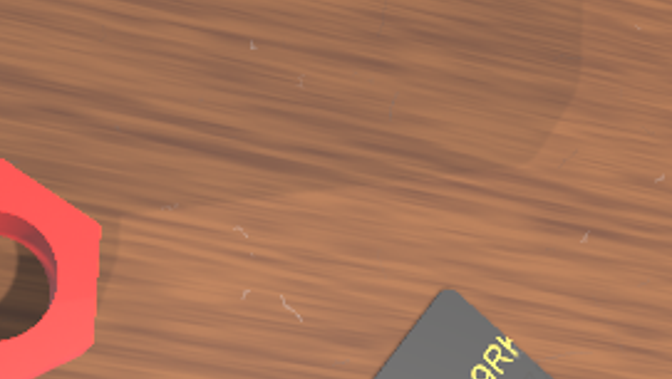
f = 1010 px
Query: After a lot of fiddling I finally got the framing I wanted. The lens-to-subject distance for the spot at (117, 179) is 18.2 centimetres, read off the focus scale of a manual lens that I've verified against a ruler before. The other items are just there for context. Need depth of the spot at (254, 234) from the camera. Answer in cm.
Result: approx. 18.8 centimetres
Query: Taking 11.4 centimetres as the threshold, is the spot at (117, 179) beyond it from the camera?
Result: yes
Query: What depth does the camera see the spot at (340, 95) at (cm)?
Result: approx. 20.2 centimetres
